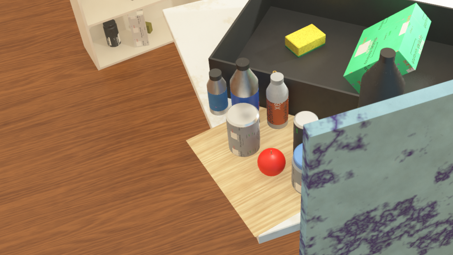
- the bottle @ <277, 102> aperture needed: 5 cm
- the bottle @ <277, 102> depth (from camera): 137 cm
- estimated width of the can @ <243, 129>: 7 cm
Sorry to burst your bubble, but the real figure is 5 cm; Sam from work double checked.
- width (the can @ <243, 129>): 5 cm
